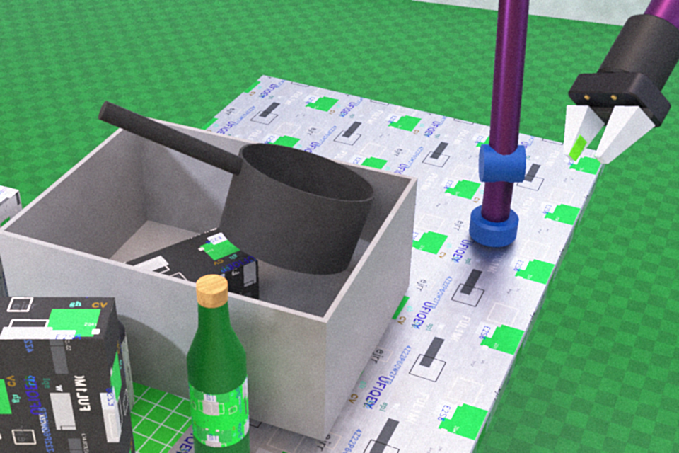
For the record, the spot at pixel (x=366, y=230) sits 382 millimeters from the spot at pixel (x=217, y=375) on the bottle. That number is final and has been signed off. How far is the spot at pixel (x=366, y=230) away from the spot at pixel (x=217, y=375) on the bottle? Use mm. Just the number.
382
